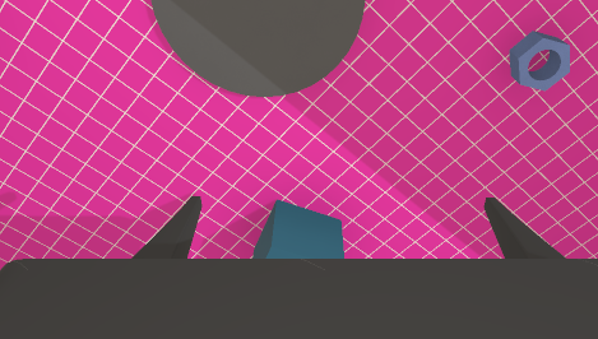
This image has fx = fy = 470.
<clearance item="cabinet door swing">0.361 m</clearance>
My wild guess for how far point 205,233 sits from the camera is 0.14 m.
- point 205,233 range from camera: 0.314 m
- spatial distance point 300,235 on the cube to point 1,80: 0.181 m
